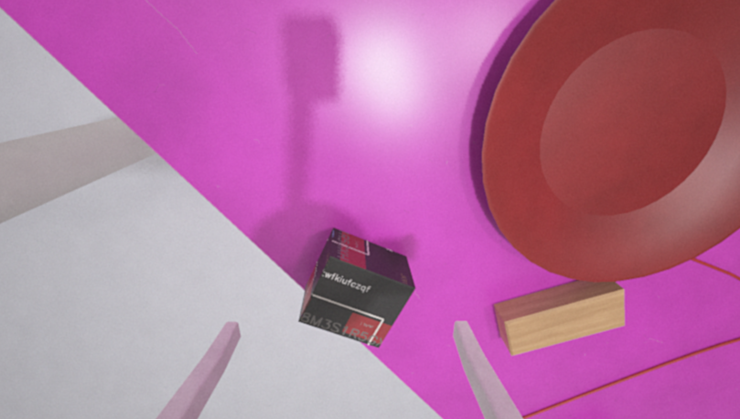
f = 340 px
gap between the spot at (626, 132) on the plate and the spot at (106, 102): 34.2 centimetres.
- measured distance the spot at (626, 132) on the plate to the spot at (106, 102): 34.2 centimetres.
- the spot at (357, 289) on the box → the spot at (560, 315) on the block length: 16.5 centimetres.
